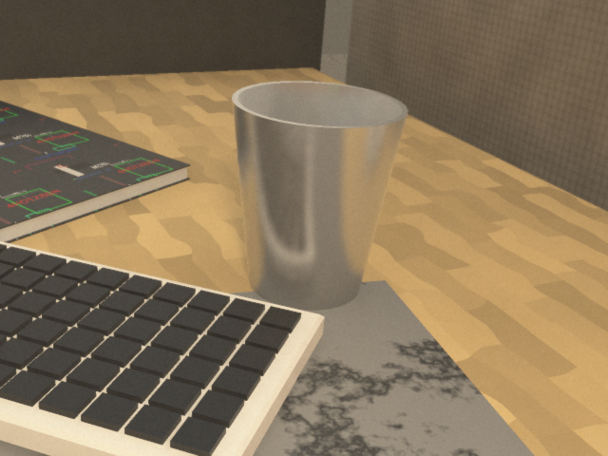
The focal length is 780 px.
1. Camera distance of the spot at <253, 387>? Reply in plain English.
The range from the camera to the spot at <253, 387> is 323 mm.
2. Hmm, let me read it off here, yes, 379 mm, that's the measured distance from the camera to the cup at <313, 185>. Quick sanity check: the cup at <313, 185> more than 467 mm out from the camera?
no
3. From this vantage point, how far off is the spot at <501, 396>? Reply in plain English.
The spot at <501, 396> is at a depth of 360 mm.
